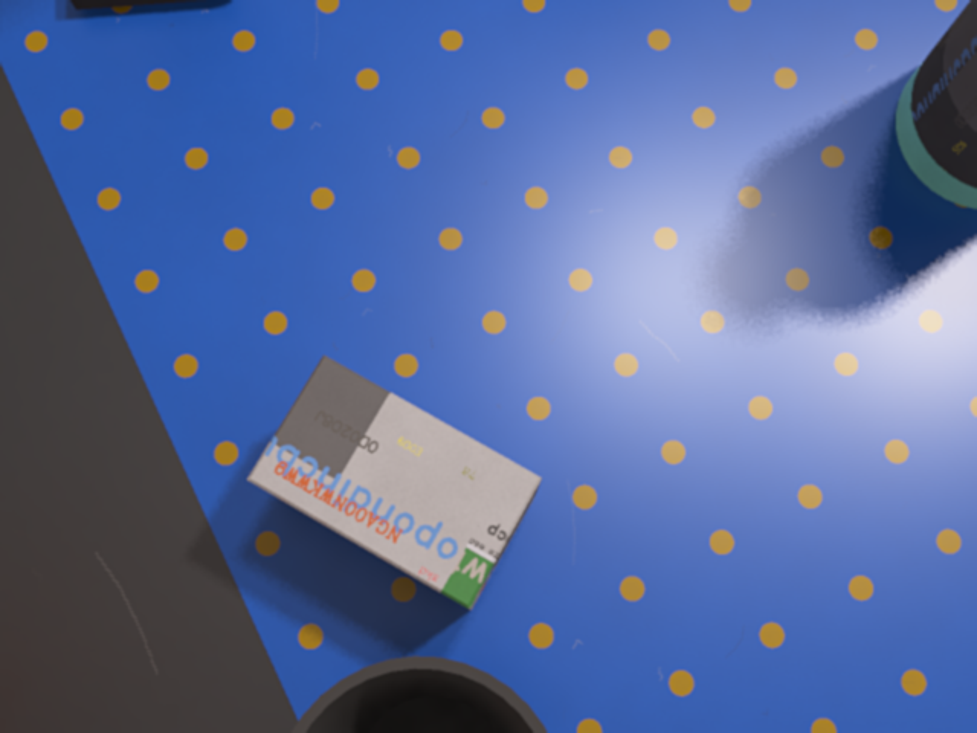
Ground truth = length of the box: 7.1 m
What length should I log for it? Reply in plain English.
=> I think there's been a mix-up: it looks like 7.1 cm, not 7.1 m.
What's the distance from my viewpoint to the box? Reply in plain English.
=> Around 32.8 cm.
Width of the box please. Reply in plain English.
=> Roughly 4 cm.
